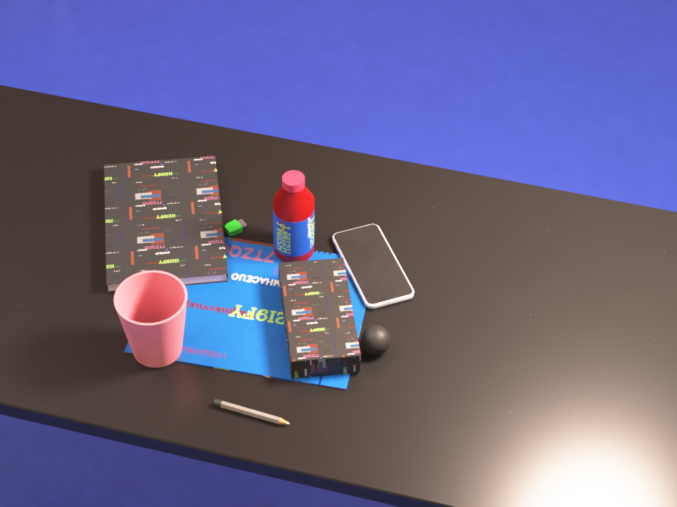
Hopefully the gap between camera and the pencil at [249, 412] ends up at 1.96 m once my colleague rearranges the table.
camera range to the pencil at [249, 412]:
1.59 m
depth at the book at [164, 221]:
1.81 m
